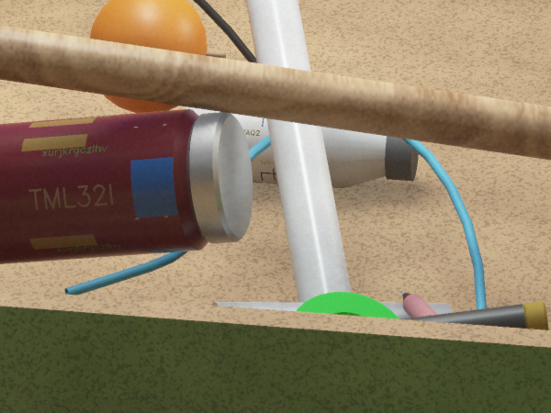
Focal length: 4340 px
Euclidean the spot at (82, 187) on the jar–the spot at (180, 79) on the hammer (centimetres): 7
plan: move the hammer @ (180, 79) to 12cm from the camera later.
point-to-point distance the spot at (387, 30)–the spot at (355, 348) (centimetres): 54
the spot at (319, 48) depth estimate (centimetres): 230
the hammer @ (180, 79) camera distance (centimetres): 198
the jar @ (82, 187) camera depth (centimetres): 198
